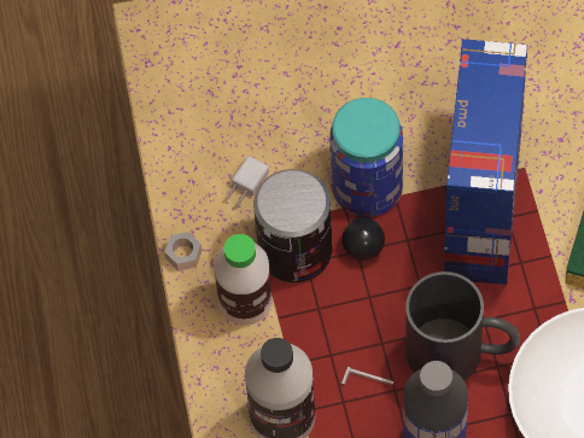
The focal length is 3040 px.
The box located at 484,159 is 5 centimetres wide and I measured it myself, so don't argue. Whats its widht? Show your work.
Physical size = 5.0 cm (as stated)
There's nothing to calculate: the width is 5.0 cm.
